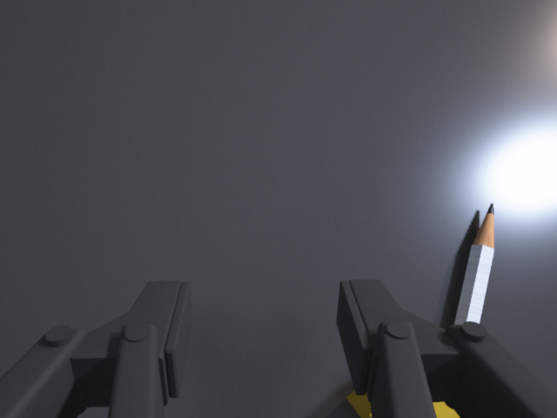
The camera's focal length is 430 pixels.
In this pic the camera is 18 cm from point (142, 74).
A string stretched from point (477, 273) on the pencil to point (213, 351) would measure 10.1 cm.
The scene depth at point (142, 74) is 18 cm.
